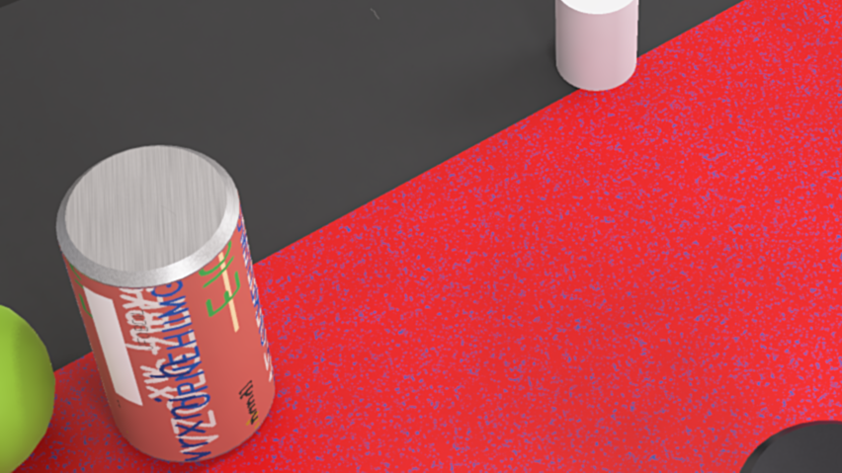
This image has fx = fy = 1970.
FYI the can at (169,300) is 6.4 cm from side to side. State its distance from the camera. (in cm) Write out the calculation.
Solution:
Physical span = 6.4 cm (your figure)
Edges: (83, 321), (256, 286)
Span in the image = √((256 − 83)² + (321 − 286)²) = 177 px
Distance from the camera = focal length × physical span / span in the image = 1970 × 6.4 / 177 = 71.2 cm
